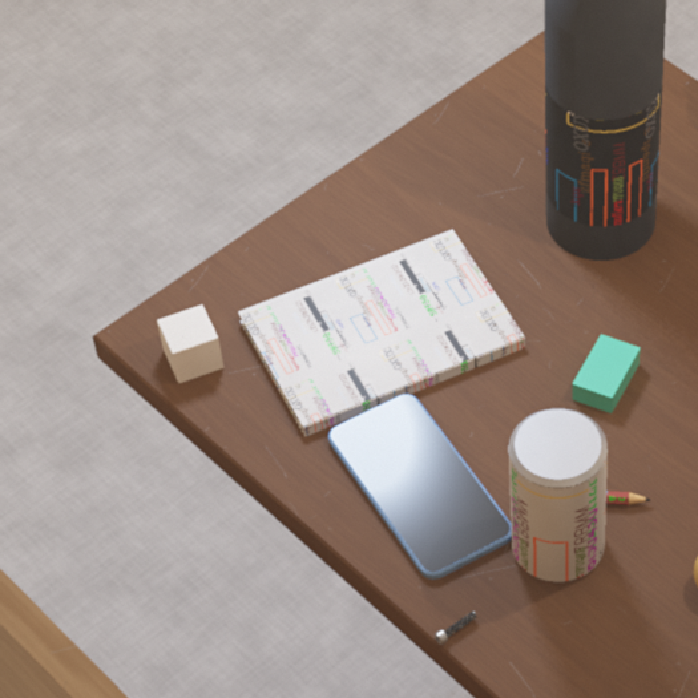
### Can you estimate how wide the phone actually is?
Somewhere near 0.07 m.

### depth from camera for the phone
About 1.57 m.

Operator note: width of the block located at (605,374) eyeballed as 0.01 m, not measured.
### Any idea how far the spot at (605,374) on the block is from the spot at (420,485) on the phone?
About 0.17 m.

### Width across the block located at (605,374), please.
roughly 0.04 m

